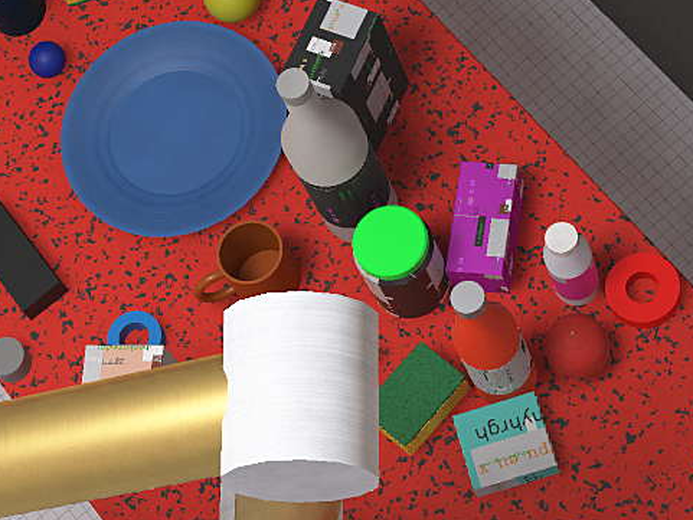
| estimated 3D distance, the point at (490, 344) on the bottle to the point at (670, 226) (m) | 1 |
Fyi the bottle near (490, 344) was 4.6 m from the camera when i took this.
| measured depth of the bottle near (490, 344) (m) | 4.6 |
